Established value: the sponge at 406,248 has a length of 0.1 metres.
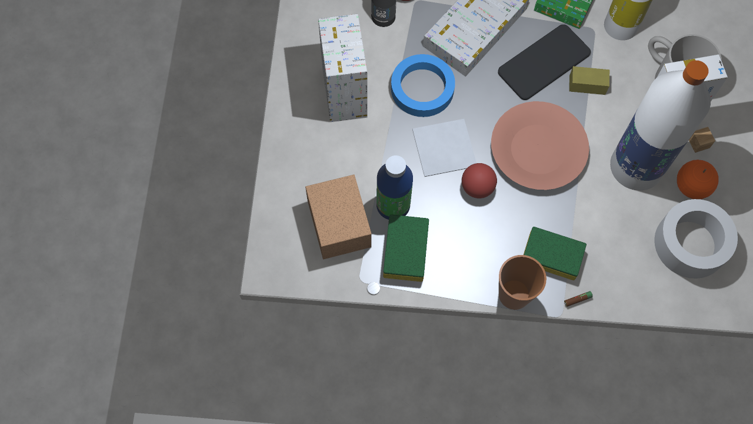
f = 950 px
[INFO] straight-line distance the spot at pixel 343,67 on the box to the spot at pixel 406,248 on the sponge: 0.29 metres.
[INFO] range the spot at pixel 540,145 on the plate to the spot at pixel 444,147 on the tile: 0.16 metres.
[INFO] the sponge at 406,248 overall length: 0.1 metres.
